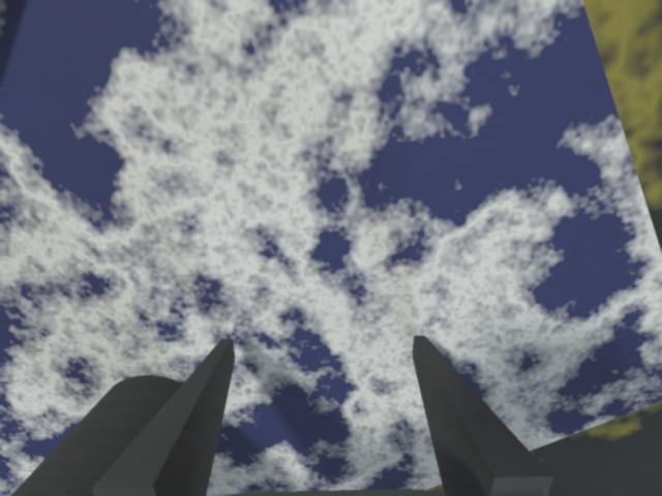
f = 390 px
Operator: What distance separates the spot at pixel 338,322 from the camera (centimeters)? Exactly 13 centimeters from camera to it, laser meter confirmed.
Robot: 13
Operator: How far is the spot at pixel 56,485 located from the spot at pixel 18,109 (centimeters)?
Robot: 9.6
